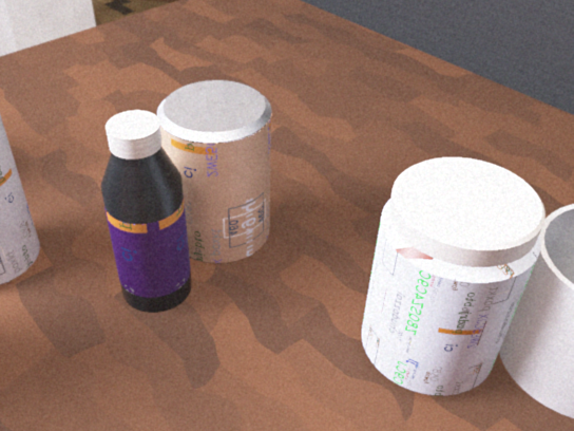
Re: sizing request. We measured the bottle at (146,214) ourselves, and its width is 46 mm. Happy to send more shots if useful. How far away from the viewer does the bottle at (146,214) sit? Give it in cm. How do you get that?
Physical span = 4.6 cm (from the question)
Edges: (106, 218), (183, 204)
Span in the image = sqrt((183 - 106)^2 + (218 - 204)^2) = 78 px
Focal length ≈ 630 px
Distance = focal length * physical span / span in the image = 630 * 4.6 / 78 = 37.2 cm
